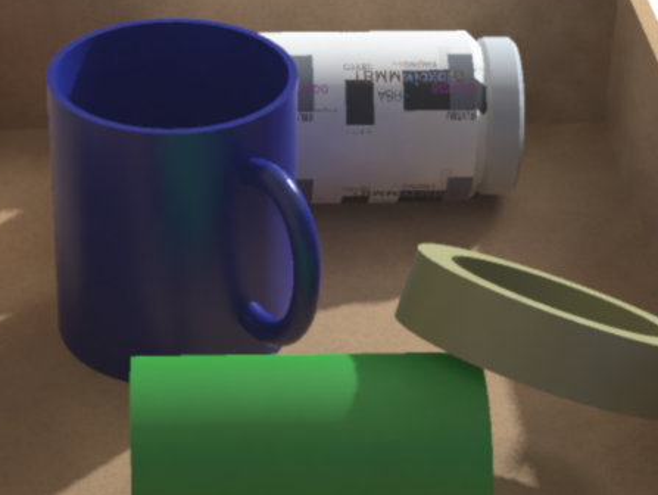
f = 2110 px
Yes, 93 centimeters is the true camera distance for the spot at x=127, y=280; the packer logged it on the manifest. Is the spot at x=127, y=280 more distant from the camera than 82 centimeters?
Yes
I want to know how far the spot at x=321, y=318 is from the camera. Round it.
Roughly 101 centimeters
